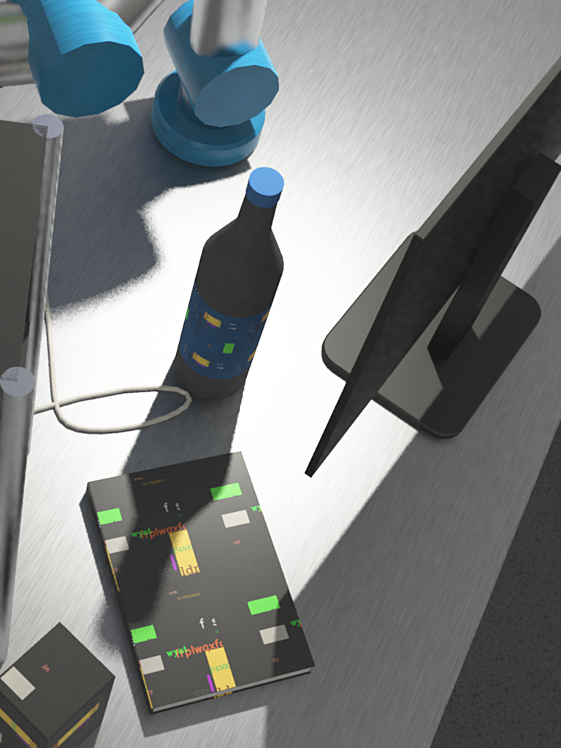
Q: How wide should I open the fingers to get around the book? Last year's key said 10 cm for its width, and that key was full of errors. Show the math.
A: Distance from the camera ~ 131.0 cm
Edge pixels: (116, 600), (277, 555)
Size in the image = sqrt((277 - 116)**2 + (600 - 555)**2) = 167 px
Focal length ~ 1440 px
Real size = distance from the camera * size in the image / focal length = 131.0 * 167 / 1440 = 15.2 cm
